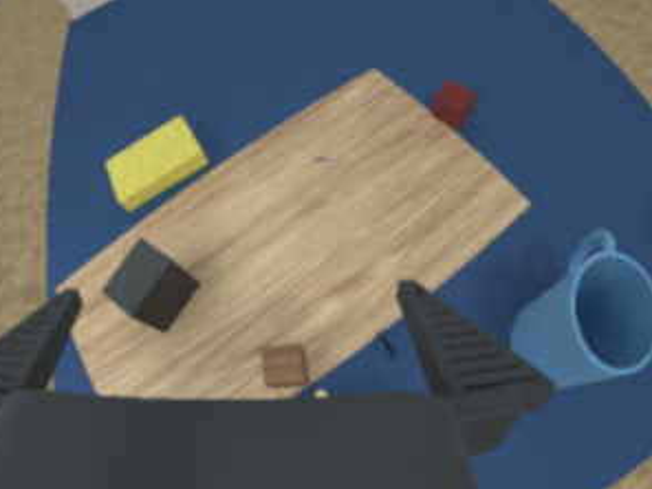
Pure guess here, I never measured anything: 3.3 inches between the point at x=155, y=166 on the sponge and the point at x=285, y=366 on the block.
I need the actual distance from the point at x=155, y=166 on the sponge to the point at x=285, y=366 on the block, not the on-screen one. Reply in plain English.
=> About 9.5 inches.
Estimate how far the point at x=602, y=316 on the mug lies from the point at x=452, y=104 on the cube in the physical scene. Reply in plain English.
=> Straight line: 9.2 inches.
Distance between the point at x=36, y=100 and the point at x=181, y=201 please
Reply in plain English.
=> Roughly 73.9 inches.
